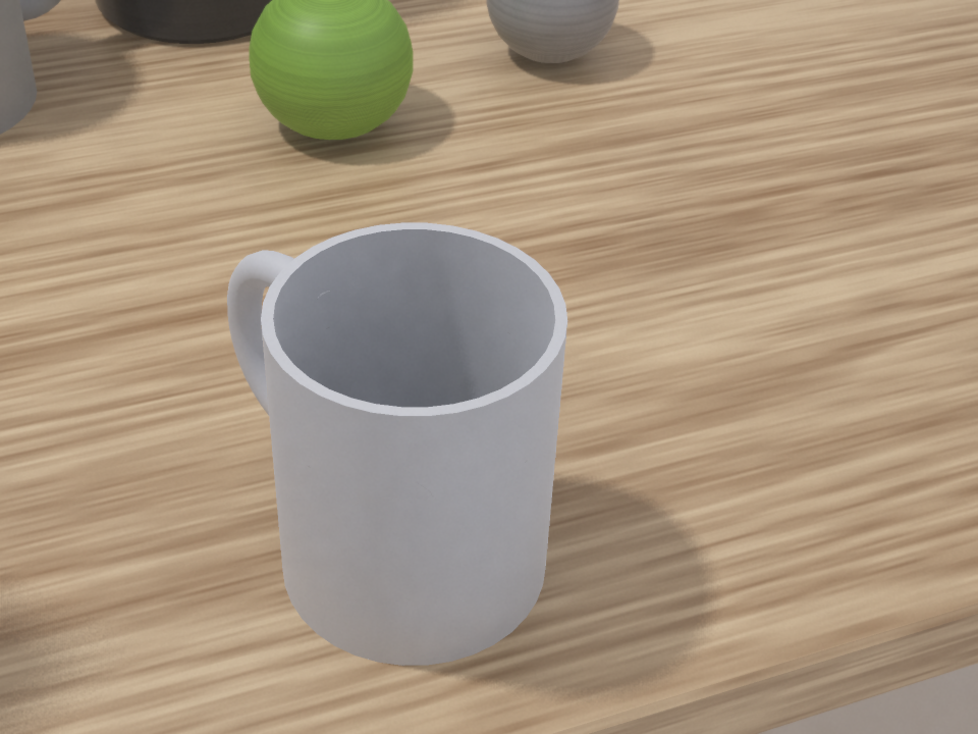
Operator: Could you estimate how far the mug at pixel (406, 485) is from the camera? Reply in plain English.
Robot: The depth is 34.9 cm.
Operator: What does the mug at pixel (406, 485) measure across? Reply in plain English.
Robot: It measures about 7.4 cm.
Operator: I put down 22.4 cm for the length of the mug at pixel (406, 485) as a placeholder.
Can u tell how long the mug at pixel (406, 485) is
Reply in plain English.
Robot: Around 11.7 cm, longest side.
